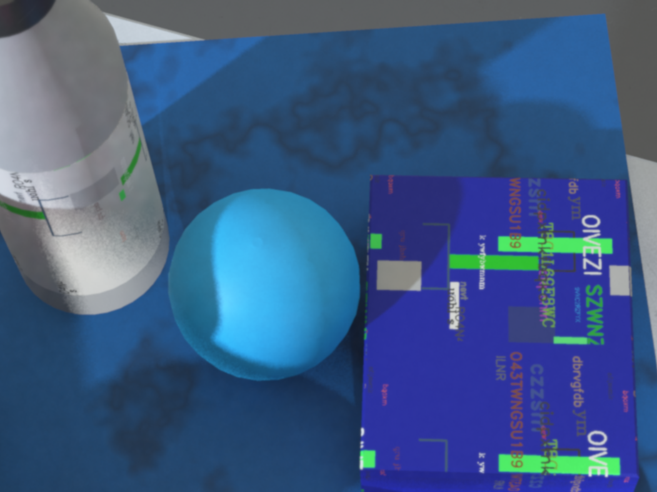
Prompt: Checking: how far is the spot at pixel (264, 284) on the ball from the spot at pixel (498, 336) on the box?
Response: 72 mm.

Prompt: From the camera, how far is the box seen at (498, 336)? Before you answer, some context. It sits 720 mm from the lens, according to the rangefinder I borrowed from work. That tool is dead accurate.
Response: 720 mm.

